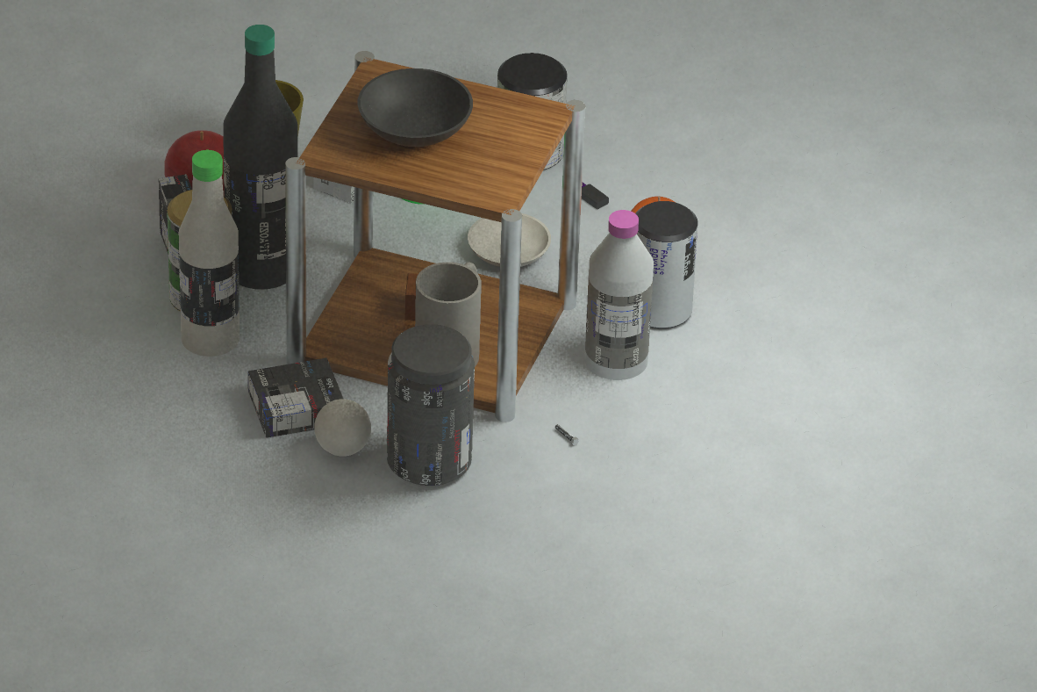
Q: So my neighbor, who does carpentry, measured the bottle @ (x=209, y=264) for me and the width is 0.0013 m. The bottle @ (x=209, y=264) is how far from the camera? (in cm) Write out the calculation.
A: 0.0013 m can't be right, so I'll go by the picture.
Physical size ≈ 5.9 cm
Edges: (179, 253), (237, 252)
Size in the image = √((237 - 179)² + (253 - 252)²) = 58 px
Focal length ≈ 4790 px
Depth = focal length × physical size / size in the image = 4790 × 5.9 / 58 = 487.3 cm
